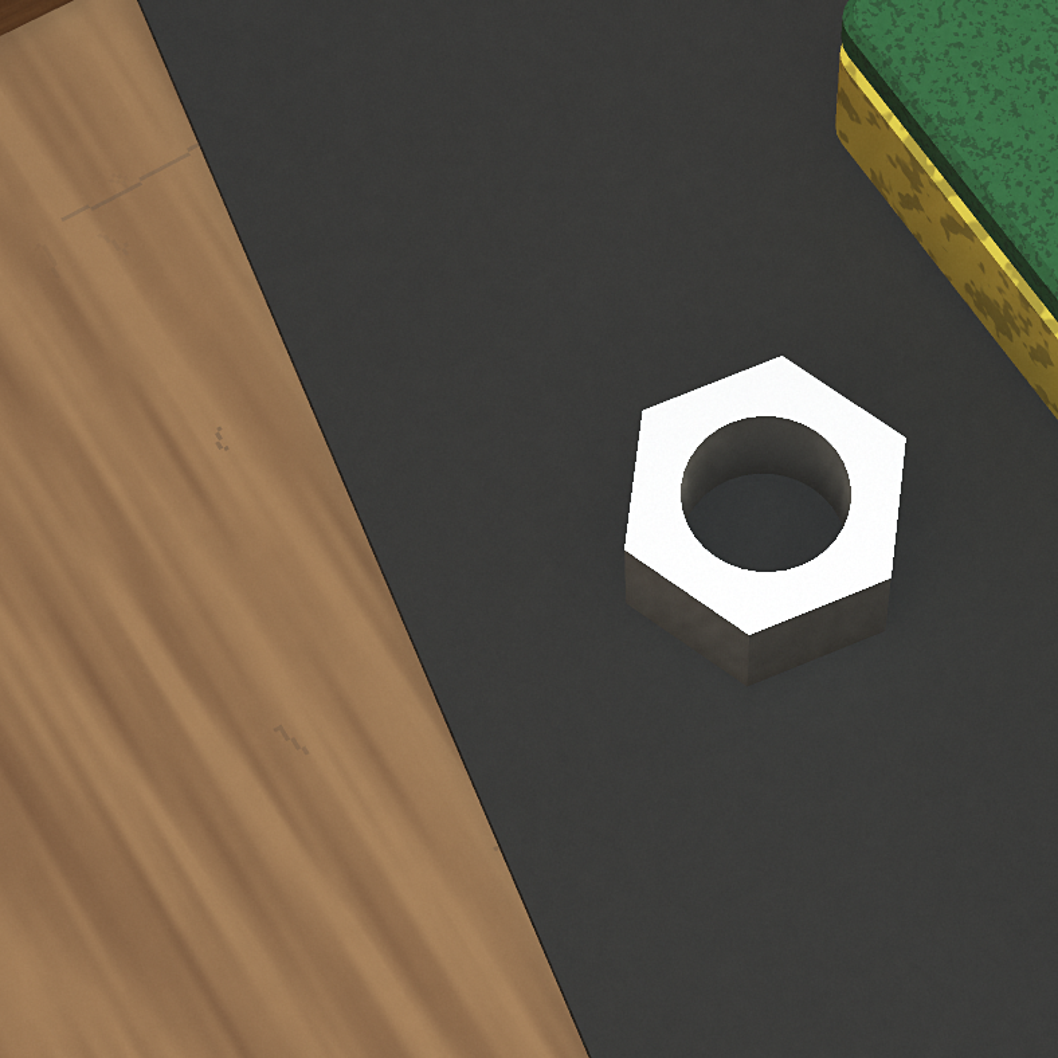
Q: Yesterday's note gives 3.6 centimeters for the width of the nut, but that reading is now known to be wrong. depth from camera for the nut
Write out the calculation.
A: True span ~ 2.6 cm
Endpoints: (630, 506), (894, 534)
Span in pixels = sqrt((894 - 630)**2 + (534 - 506)**2) = 265 px
Focal length ~ 4730 px
Distance from the camera = focal length * true span / span in pixels = 4730 * 2.6 / 265 = 46.4 cm
